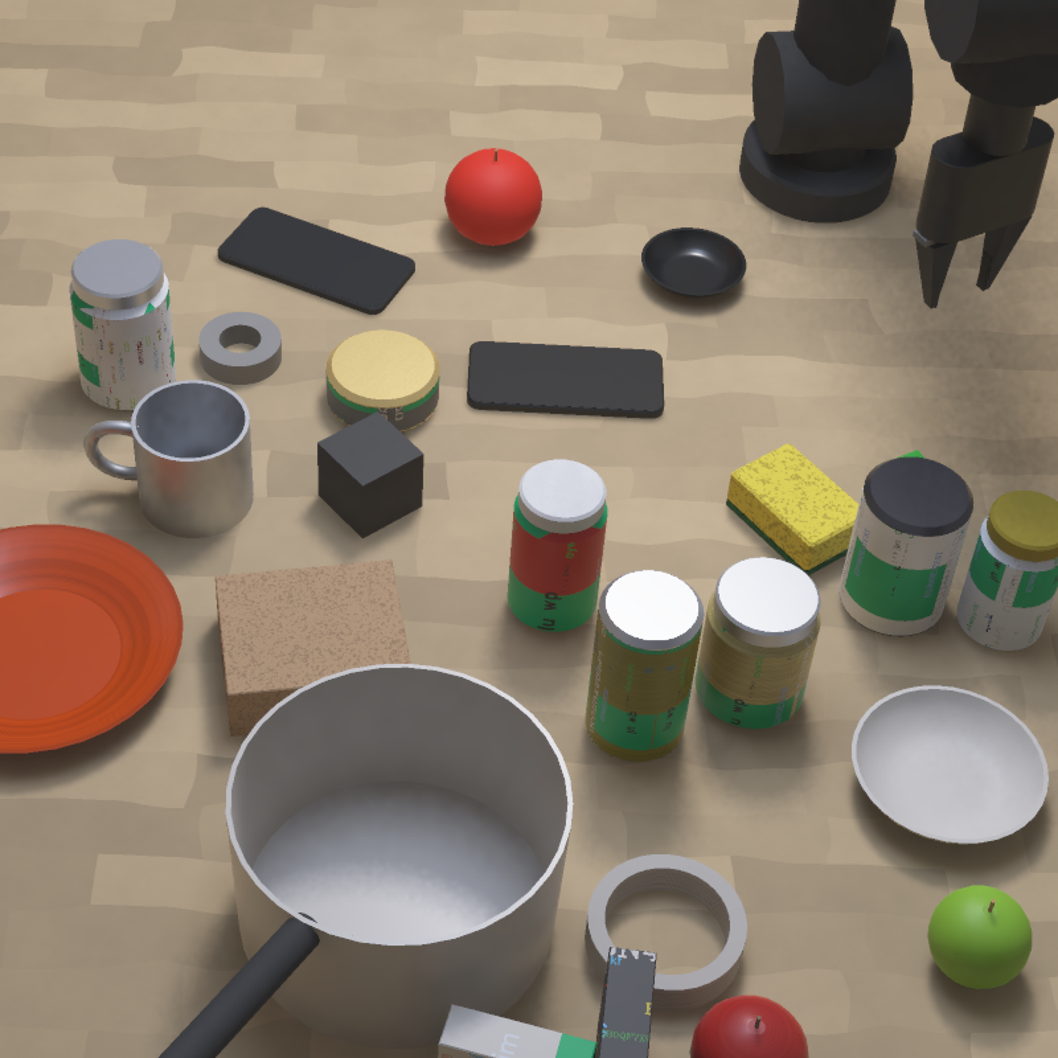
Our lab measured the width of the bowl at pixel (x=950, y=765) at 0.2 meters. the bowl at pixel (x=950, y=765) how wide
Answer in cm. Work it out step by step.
Physical size ≈ 20.0 cm (as stated)
No estimate is needed, so the answer is 20.0 cm.
